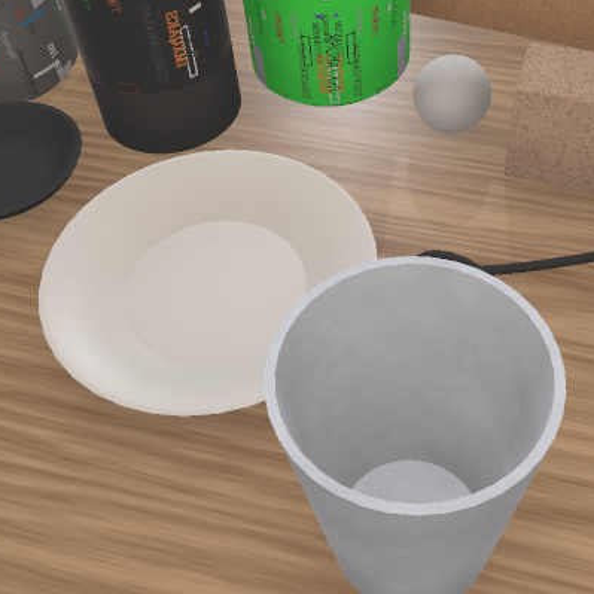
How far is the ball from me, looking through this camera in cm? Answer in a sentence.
The range from the camera to the ball is 43.7 cm.
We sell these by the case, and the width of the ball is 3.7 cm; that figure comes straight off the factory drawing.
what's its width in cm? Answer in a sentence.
The ball has a width of 3.7 cm.
